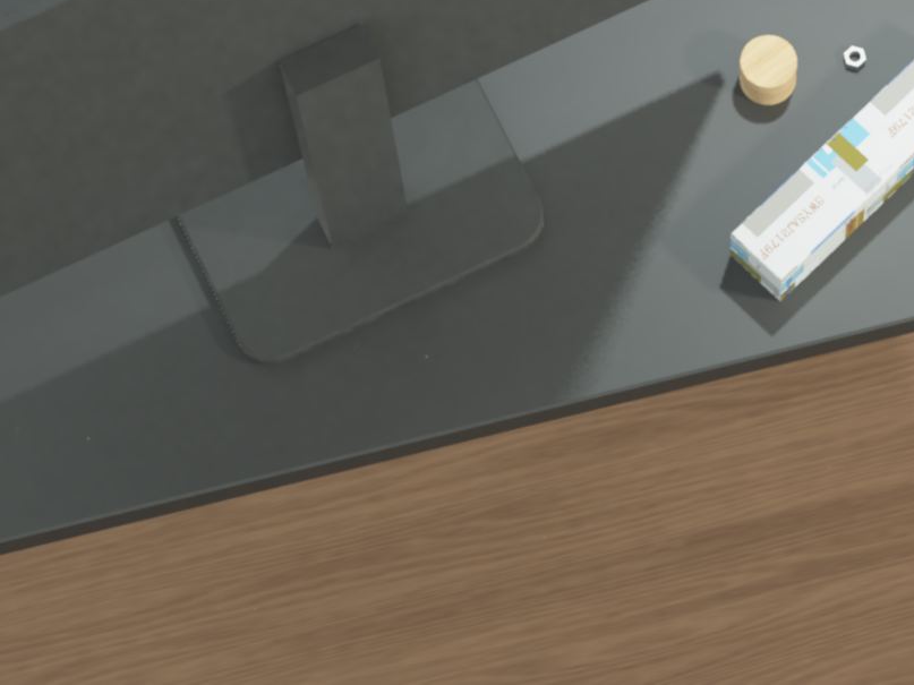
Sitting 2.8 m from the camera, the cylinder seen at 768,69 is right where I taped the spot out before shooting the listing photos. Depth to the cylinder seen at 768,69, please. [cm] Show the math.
Distance = 280.0 cm (your figure)
No estimate is needed, so the answer is 280.0 cm.
